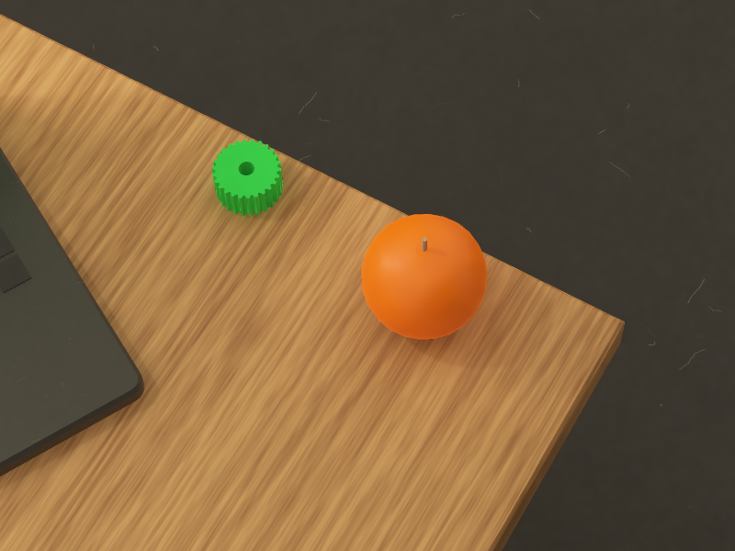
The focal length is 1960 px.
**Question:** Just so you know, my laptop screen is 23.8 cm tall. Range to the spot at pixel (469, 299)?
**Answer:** around 95.6 cm

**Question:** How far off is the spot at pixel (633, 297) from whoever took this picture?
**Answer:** around 172.6 cm

